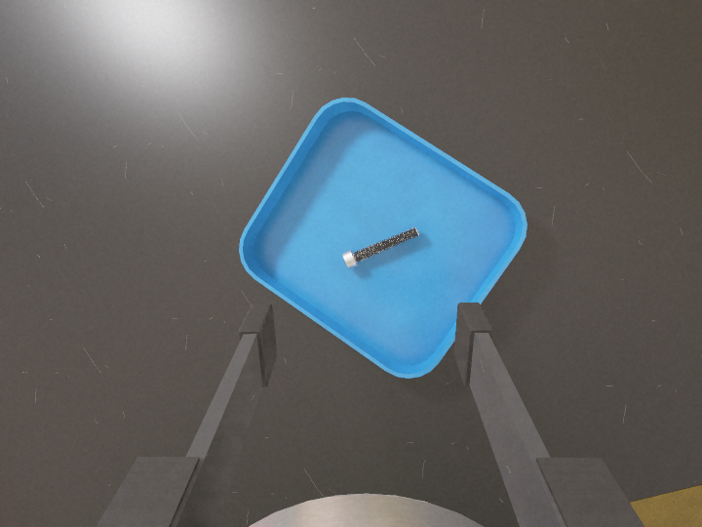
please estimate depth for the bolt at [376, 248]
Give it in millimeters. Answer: 374
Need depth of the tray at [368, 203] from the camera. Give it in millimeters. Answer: 385
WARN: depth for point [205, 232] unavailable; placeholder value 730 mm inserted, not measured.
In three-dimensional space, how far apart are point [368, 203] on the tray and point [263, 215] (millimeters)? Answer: 90
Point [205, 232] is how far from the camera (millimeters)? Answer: 411
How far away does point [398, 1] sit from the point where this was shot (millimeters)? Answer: 376
